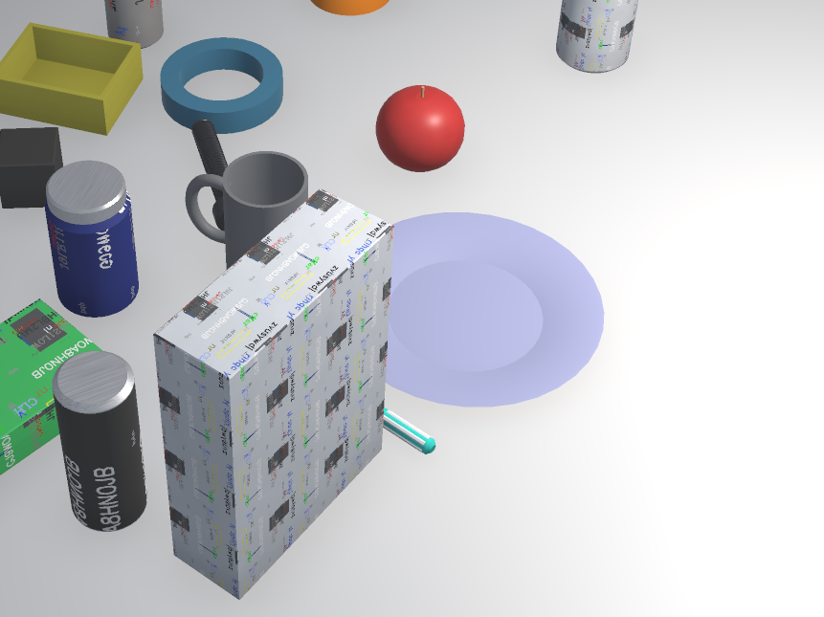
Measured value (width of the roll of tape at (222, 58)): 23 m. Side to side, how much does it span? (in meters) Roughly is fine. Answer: Roughly 0.1 m. The 23 m figure must have the wrong number or unit.
